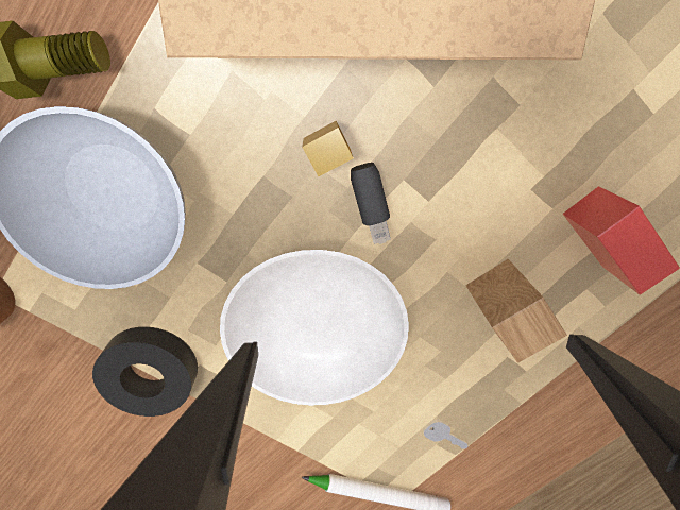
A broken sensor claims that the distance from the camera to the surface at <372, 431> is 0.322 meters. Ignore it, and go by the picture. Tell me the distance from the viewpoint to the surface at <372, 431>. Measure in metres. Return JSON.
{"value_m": 0.371}

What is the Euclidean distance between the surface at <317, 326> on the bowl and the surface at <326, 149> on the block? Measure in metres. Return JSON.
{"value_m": 0.137}

